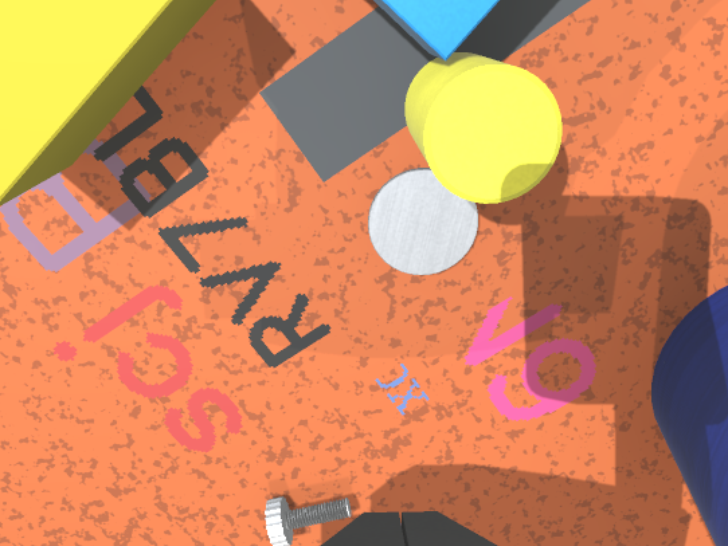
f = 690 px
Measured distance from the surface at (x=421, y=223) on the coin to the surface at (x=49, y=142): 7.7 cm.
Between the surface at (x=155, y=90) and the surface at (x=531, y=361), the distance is 10.6 cm.
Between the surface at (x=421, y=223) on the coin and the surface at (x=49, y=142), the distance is 7.7 cm.
